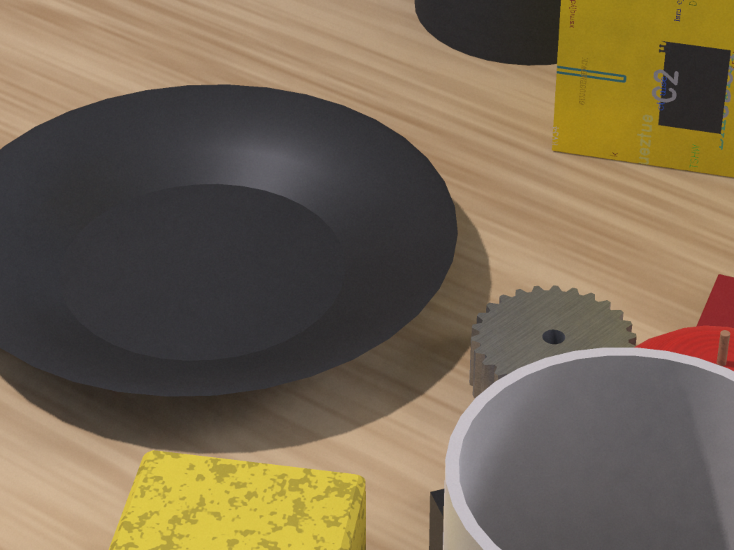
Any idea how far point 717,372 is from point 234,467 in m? 0.143m.
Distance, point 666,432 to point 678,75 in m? 0.233m.
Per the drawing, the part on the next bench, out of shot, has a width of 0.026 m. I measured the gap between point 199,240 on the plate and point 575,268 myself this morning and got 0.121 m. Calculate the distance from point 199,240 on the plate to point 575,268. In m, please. 0.121m.
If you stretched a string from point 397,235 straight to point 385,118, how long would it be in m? 0.085m.
